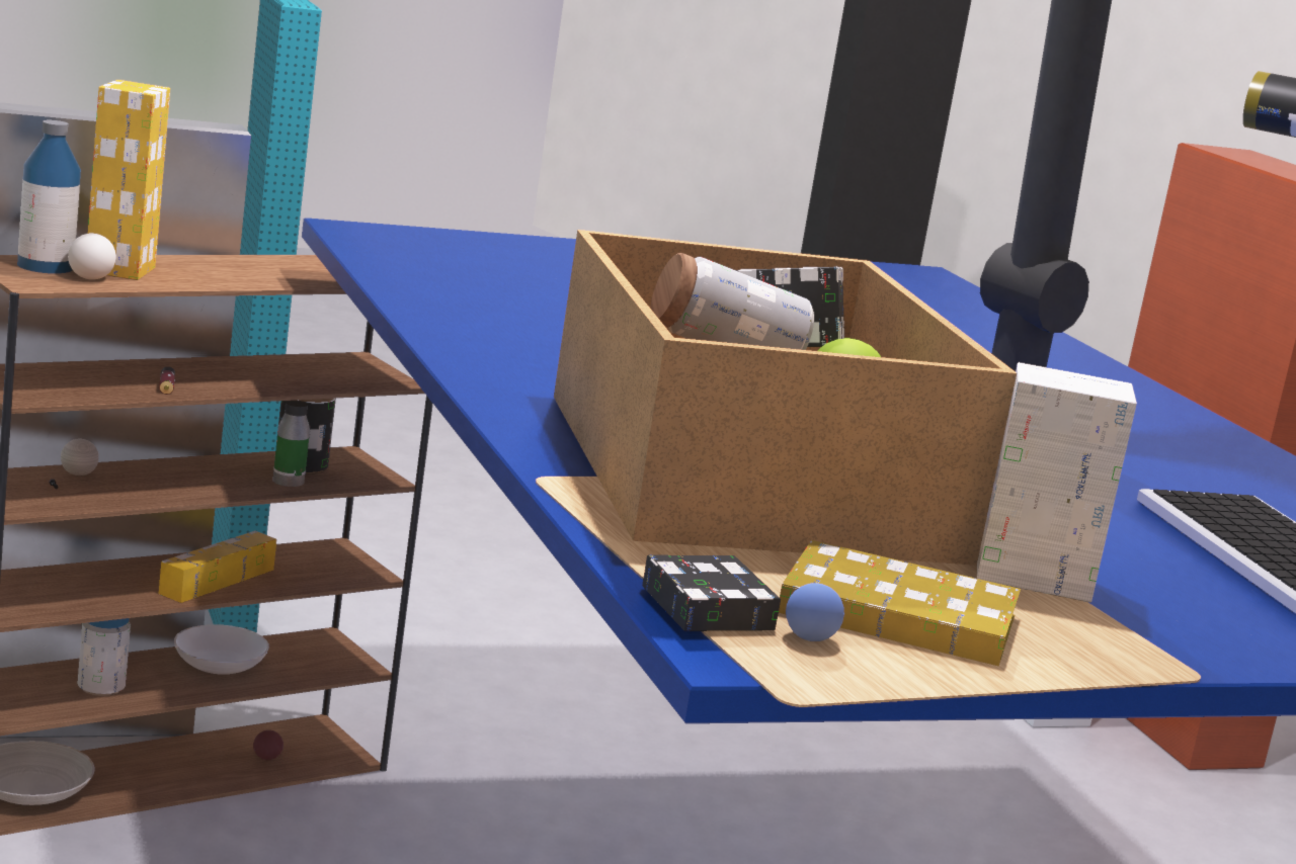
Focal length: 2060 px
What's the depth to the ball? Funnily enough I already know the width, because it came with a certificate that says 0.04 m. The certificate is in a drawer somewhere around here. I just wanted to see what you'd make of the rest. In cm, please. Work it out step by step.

Physical size = 4.0 cm (from the question)
Edges: (786, 612), (843, 612)
Size in pixels = 843 - 786 = 57 px
Depth = focal length * physical size / size in pixels = 2060 * 4.0 / 57 = 144.6 cm
